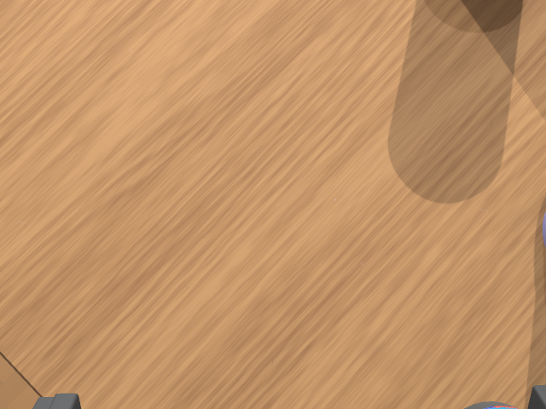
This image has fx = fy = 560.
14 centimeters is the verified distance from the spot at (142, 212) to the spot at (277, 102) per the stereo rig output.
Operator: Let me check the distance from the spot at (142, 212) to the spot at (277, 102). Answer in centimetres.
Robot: 14 centimeters
